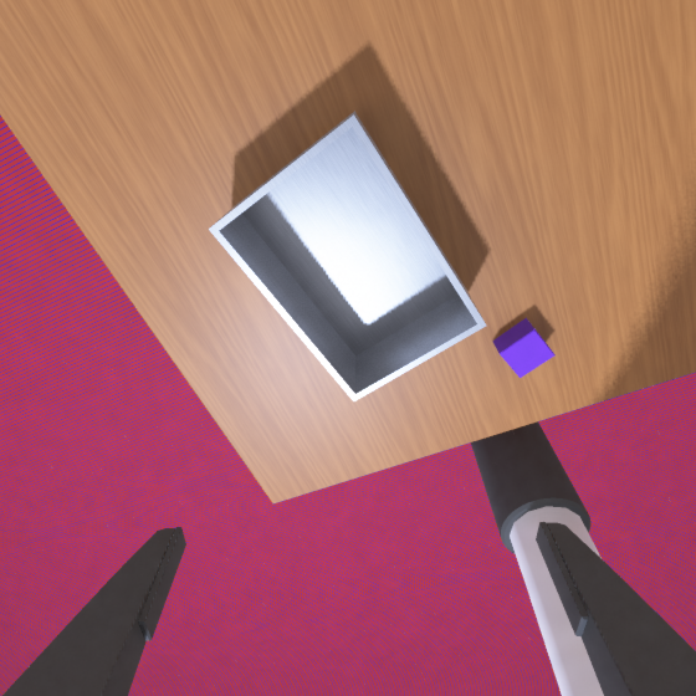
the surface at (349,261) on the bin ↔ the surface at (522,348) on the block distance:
154 mm
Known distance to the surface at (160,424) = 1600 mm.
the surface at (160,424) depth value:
1600 mm
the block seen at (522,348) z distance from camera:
374 mm
